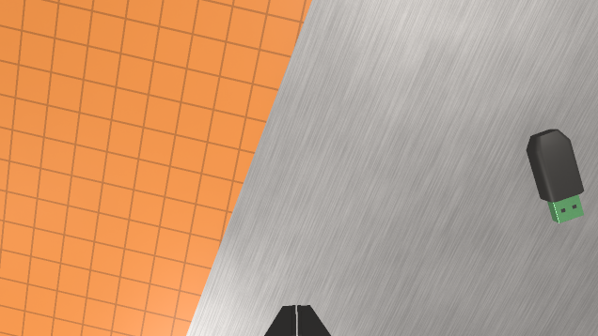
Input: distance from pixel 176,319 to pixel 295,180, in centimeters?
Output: Approximately 10.2 cm.
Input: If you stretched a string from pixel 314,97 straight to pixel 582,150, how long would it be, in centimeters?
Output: Approximately 13.2 cm.
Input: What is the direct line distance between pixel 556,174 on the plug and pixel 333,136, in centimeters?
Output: Approximately 10.3 cm.
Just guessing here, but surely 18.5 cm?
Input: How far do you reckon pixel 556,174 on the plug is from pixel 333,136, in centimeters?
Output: Approximately 10.3 cm.
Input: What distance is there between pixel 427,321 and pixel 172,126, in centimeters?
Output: Approximately 16.7 cm.
